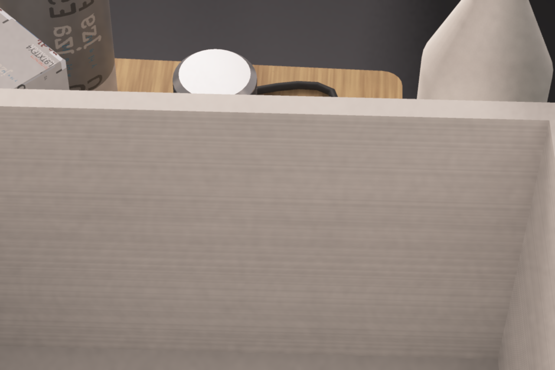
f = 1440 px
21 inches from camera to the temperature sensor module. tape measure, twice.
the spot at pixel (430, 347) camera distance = 35.9 inches
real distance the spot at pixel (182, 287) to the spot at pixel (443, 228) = 6.4 inches
